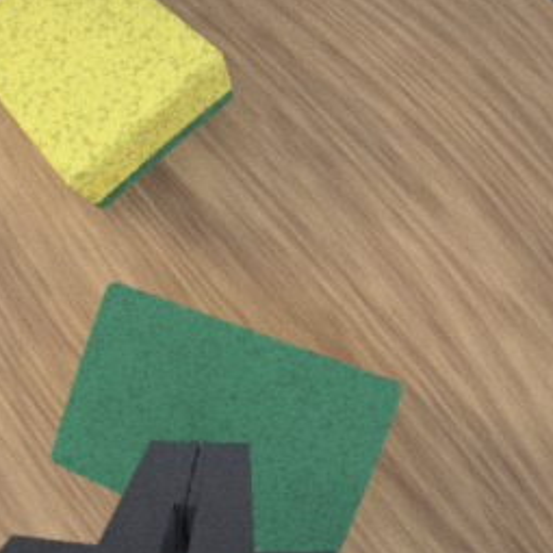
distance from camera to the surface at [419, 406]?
The surface at [419, 406] is at a depth of 17 cm.
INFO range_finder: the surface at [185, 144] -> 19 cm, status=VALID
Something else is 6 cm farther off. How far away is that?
It works out to 25 cm.
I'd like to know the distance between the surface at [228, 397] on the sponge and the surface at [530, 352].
Taking depth into account, the surface at [228, 397] on the sponge and the surface at [530, 352] are 11 cm apart.
